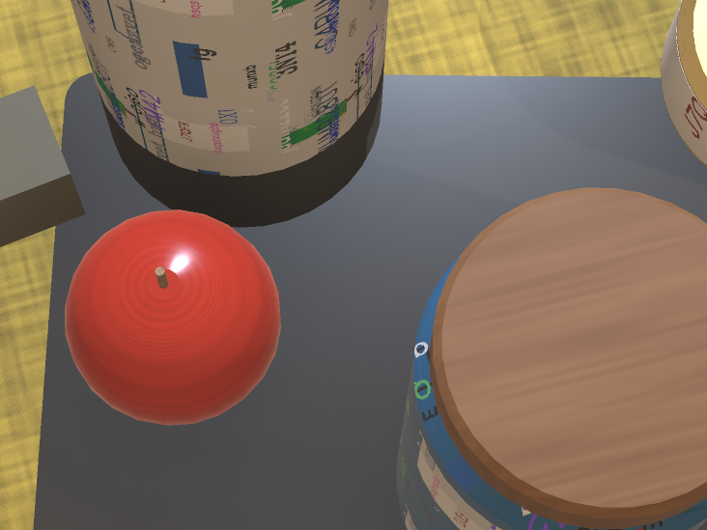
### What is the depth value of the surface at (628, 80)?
approx. 52.7 centimetres

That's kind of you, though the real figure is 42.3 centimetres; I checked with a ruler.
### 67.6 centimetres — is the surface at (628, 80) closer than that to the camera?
yes

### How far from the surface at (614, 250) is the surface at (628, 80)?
approx. 14.2 centimetres

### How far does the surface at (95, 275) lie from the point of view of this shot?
approx. 35.9 centimetres

